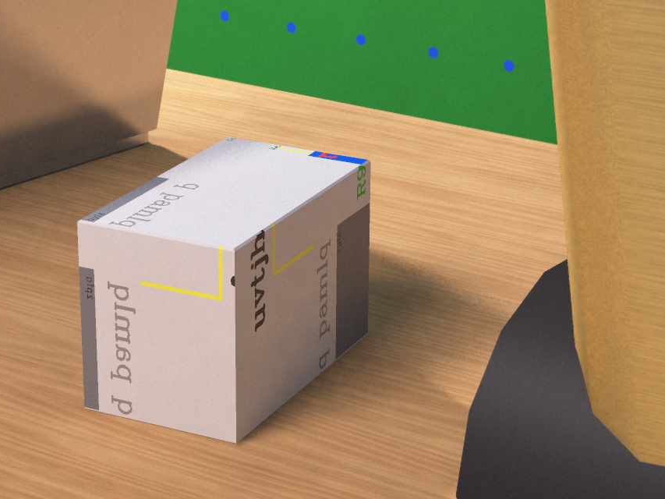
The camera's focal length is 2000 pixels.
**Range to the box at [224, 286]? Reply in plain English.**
Approximately 69.7cm.

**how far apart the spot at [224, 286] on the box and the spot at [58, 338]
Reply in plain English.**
Approximately 13.2cm.

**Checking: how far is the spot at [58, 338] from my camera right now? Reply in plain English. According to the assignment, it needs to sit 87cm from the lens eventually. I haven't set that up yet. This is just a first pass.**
Around 80.5cm.

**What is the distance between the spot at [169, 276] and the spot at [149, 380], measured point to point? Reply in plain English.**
Roughly 4.3cm in a straight line.

